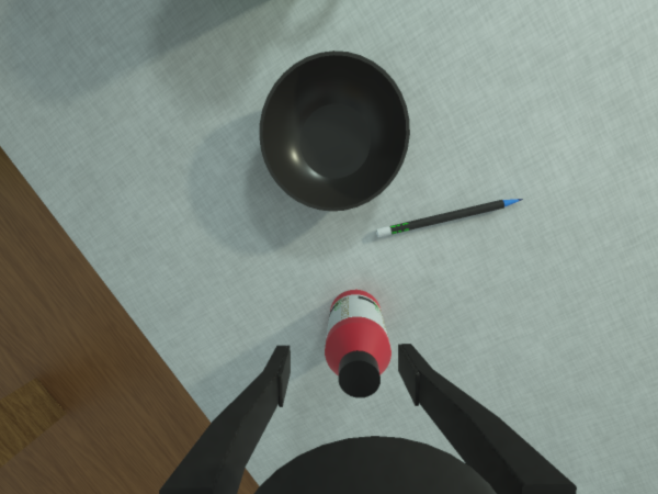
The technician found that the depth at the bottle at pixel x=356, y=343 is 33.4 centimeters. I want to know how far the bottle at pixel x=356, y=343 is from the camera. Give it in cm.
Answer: 33.4
